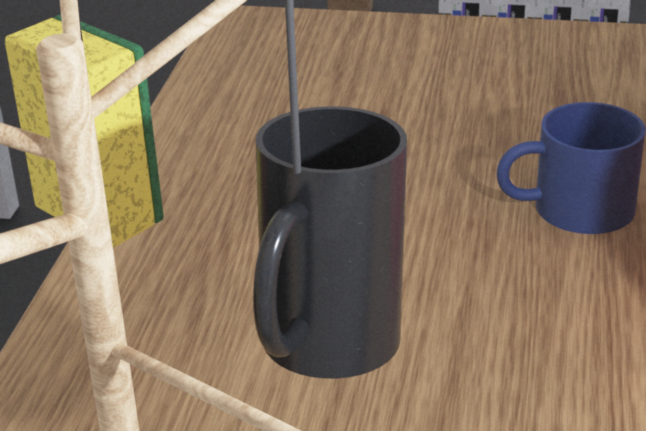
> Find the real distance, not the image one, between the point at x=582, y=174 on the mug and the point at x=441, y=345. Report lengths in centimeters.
19 cm
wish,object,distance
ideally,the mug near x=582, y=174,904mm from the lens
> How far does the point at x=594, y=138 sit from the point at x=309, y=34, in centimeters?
39.5 cm
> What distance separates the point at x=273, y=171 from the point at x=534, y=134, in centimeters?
63.6 cm
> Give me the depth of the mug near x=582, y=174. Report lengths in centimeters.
98.4 cm
